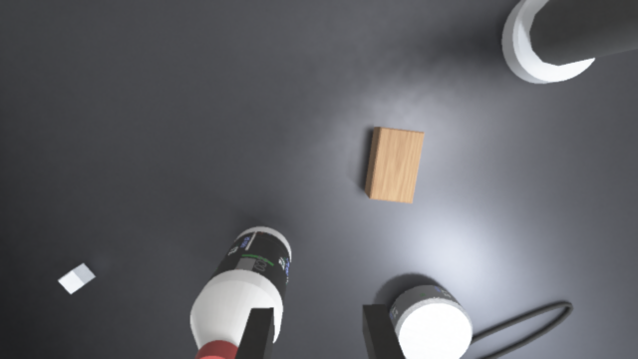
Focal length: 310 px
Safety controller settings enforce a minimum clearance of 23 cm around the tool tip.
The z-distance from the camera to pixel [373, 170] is 29.9 cm.
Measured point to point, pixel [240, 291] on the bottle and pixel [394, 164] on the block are 17.7 cm apart.
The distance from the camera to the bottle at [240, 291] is 21.6 cm.
